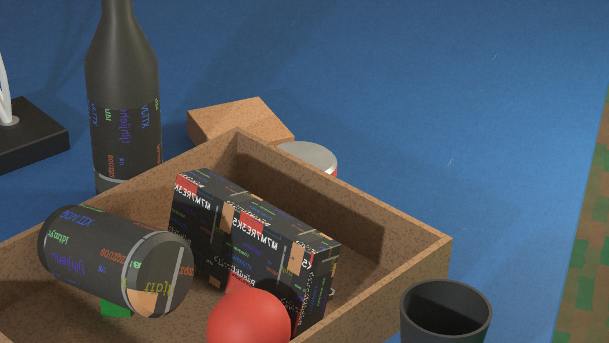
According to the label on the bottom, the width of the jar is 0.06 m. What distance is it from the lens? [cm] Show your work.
Real size ≈ 6.0 cm (your figure)
Edge pixels: (102, 298), (128, 219)
Apparent size = √((128 − 102)² + (298 − 219)²) = 83 px
Focal length ≈ 1060 px
Distance = focal length × real size / apparent size = 1060 × 6.0 / 83 = 76.6 cm
